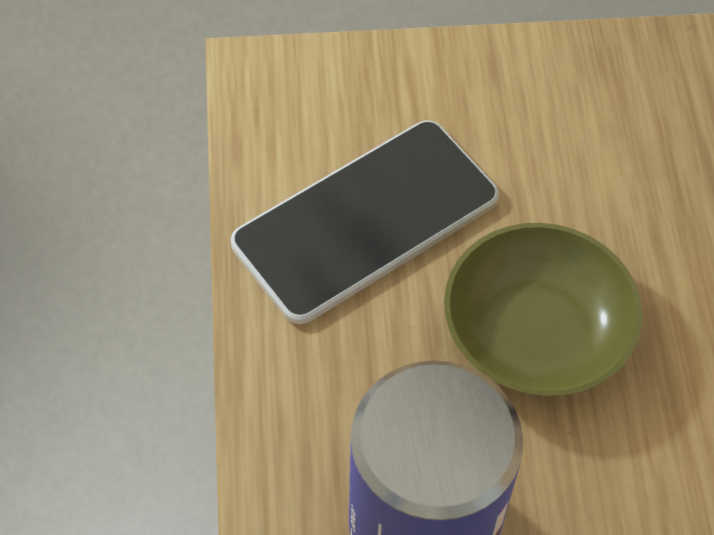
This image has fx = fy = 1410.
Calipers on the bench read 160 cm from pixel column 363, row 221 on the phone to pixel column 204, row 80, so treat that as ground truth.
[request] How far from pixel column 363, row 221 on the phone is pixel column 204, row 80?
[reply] 160 cm
